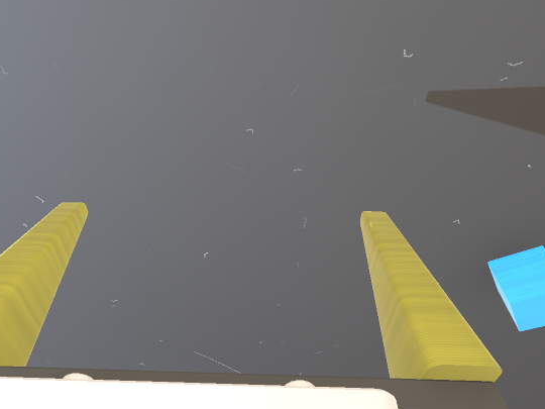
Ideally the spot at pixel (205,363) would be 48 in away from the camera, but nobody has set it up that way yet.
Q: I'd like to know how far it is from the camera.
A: Along the camera's viewing axis, the spot at pixel (205,363) is 14.7 in out.
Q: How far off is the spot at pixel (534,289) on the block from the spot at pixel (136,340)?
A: Straight-line distance, the spot at pixel (534,289) on the block to the spot at pixel (136,340): 12.3 in.
